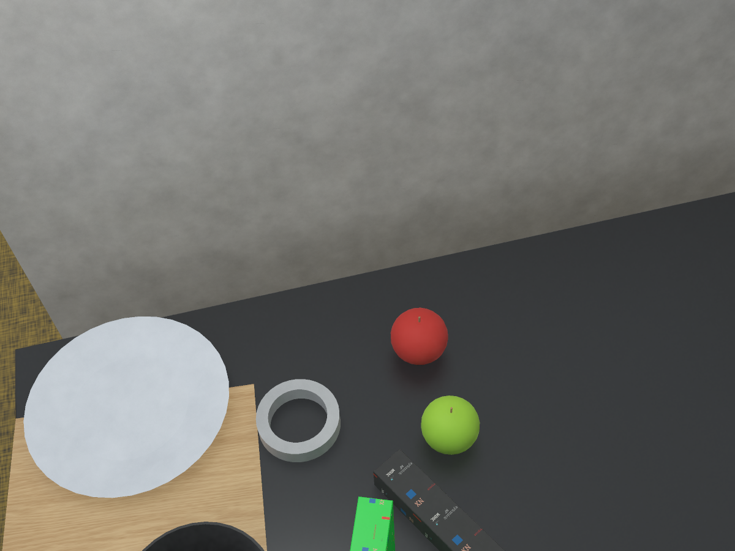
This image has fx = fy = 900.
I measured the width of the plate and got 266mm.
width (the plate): 266mm
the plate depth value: 1187mm
